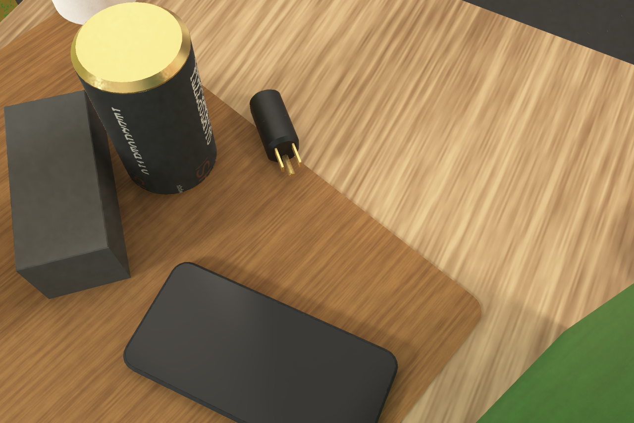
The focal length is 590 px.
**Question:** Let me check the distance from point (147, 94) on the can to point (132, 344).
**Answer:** ~15 cm

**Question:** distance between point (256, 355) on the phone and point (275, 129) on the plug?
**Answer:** ~15 cm

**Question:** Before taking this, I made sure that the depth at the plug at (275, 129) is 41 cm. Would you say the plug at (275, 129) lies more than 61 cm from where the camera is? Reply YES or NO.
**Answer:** NO

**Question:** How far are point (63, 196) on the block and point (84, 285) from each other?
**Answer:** ~6 cm

